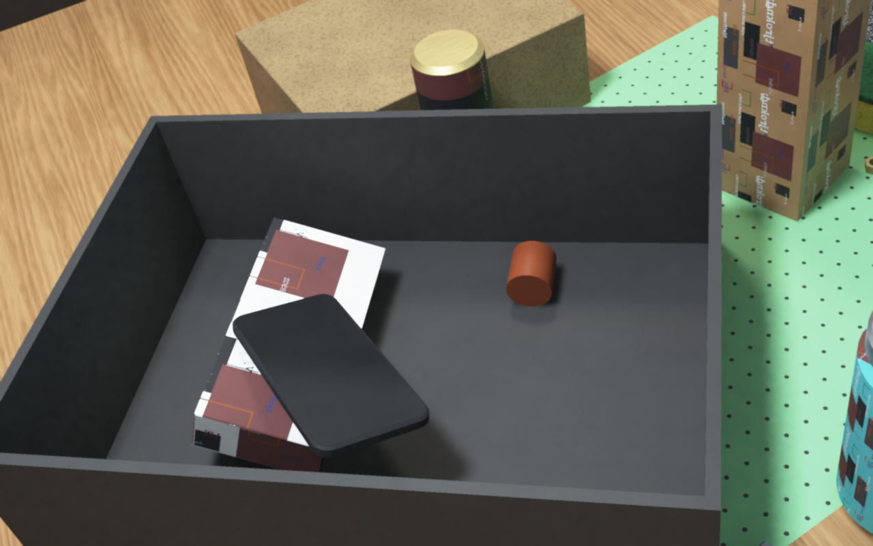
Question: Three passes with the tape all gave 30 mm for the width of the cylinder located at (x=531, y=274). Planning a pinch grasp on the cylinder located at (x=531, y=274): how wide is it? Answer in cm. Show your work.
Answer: Actual size ≈ 3.0 cm (as stated)
So the width is 3.0 cm.
